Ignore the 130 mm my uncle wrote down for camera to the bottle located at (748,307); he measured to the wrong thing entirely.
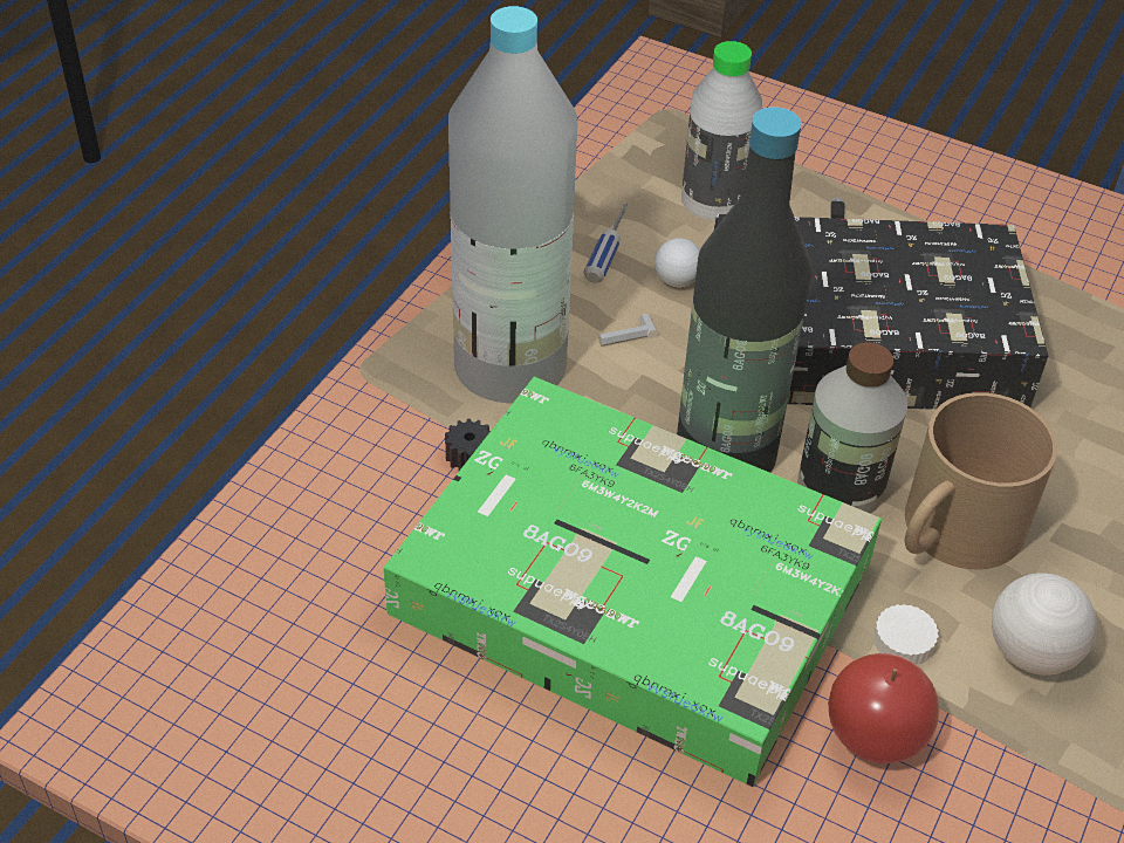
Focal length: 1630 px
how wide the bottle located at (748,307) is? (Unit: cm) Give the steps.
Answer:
Depth ~ 107.3 cm
Edges: (695, 275), (807, 296)
Apparent size = sqrt((807 - 695)**2 + (296 - 275)**2) = 114 px
Real size = depth * apparent size / focal length = 107.3 * 114 / 1630 = 7.5 cm
